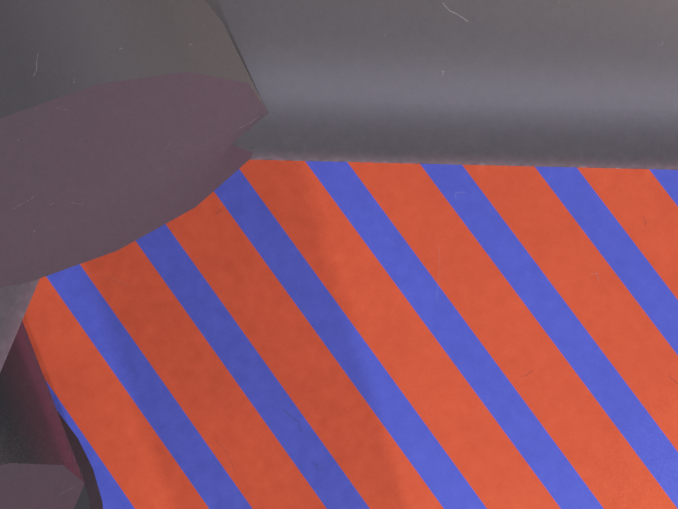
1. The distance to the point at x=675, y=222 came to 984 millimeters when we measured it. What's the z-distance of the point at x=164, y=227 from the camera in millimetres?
Approx. 980 millimeters.
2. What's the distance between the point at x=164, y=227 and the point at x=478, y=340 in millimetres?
Approx. 88 millimeters.
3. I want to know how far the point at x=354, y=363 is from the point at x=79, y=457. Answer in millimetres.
Approx. 82 millimeters.
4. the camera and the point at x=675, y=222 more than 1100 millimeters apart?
No.
